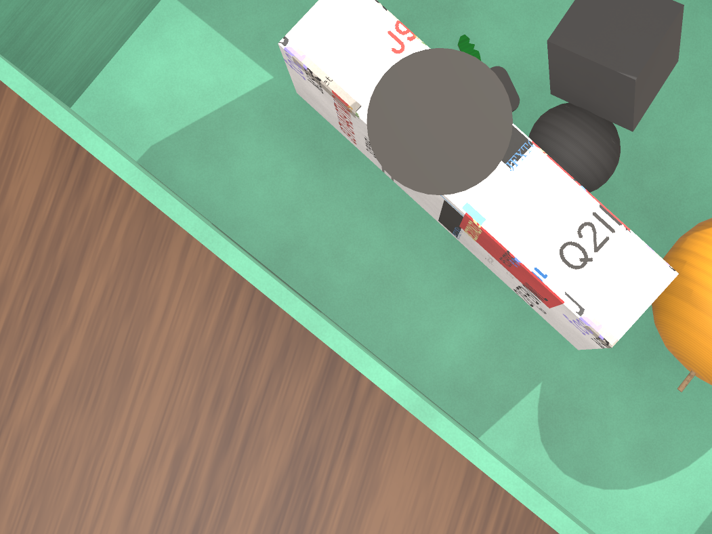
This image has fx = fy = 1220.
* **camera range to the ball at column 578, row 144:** 53.8 centimeters
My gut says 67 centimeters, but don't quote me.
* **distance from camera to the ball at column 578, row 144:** 53.8 centimeters
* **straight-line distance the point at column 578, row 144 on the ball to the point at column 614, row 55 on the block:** 4.7 centimeters
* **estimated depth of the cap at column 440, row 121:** 46.1 centimeters
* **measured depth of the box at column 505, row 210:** 48.6 centimeters
